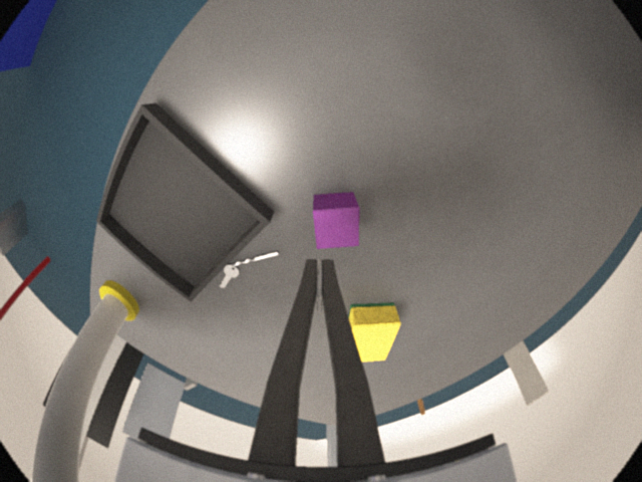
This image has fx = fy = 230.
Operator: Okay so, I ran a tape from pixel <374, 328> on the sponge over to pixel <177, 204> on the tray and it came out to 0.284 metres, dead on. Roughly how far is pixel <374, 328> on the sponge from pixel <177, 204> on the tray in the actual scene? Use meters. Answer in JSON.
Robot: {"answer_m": 0.284}
